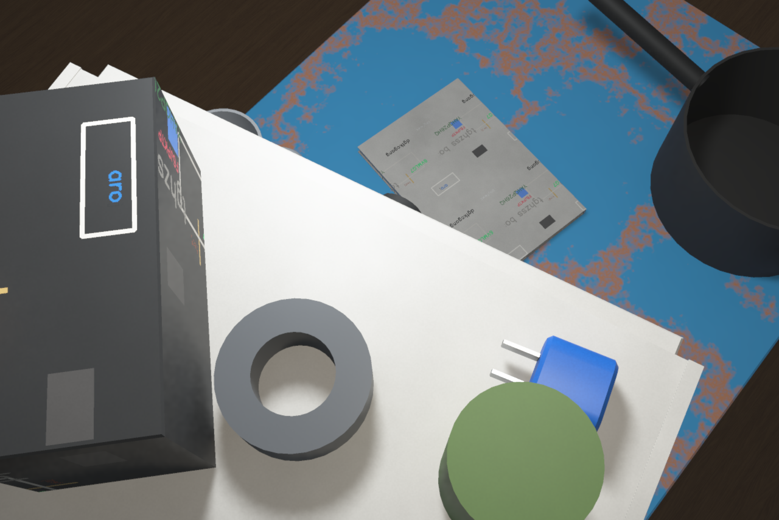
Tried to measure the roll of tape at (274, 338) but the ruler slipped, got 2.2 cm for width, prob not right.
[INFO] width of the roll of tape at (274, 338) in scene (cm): 5.9
